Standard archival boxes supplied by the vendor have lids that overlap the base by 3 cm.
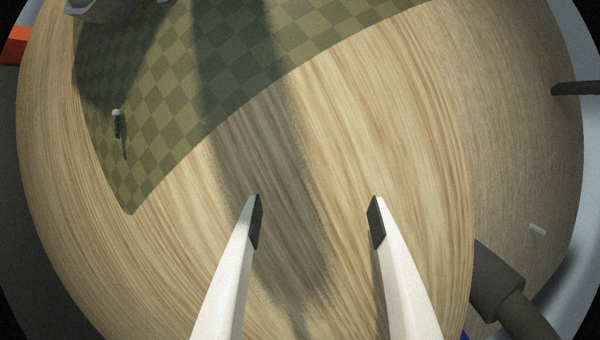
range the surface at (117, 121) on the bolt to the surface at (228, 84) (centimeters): 11.6
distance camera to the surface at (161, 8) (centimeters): 10.7
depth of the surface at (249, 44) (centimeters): 11.3
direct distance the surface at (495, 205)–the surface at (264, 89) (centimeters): 184.6
